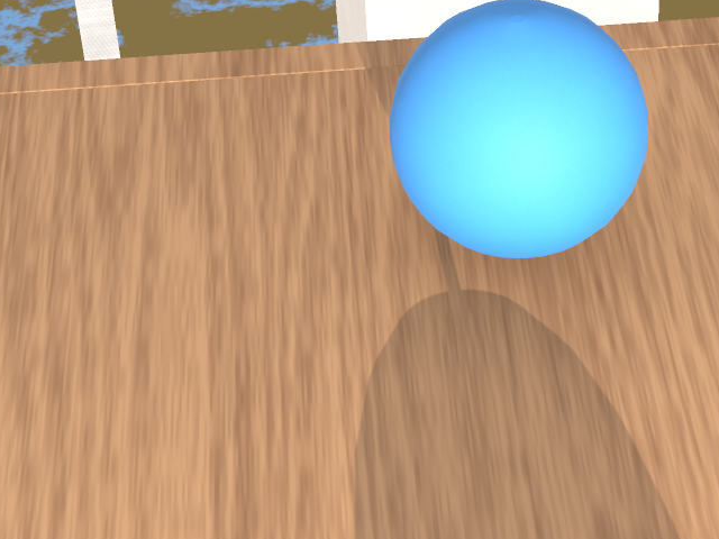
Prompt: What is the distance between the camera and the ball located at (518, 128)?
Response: Around 518 millimeters.

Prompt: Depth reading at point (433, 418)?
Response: It's roughly 518 millimeters from the lens.

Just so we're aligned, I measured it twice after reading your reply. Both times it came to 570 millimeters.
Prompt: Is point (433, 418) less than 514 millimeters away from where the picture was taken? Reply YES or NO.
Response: NO

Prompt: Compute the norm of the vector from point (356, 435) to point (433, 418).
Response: Straight line: 21 millimeters.

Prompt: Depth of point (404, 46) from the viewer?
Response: 708 millimeters from the camera.

